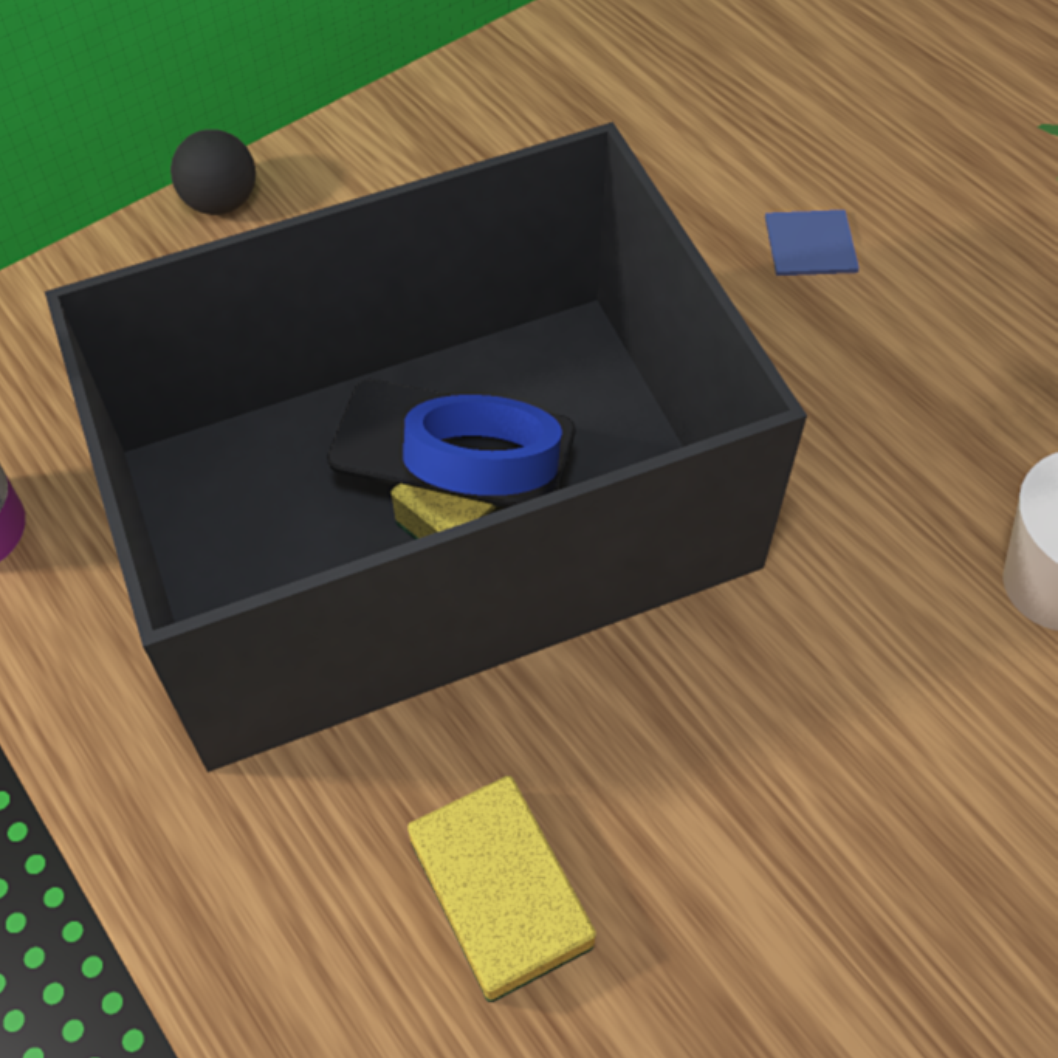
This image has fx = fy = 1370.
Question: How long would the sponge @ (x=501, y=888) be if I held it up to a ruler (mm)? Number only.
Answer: 107

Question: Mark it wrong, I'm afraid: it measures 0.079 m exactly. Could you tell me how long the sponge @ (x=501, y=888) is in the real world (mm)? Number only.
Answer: 79

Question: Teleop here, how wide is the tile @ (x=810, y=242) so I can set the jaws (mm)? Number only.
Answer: 47

